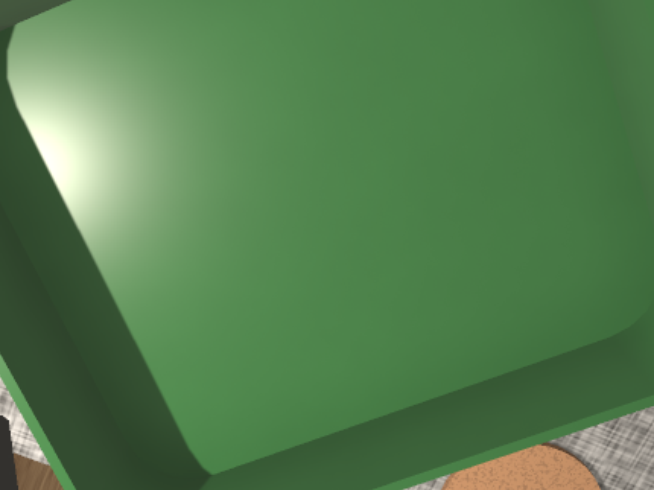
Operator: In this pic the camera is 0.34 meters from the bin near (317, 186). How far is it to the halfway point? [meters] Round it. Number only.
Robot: 0.17
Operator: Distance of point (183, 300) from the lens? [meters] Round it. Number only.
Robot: 0.36
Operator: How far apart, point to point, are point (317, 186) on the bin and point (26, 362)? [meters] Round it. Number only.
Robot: 0.16
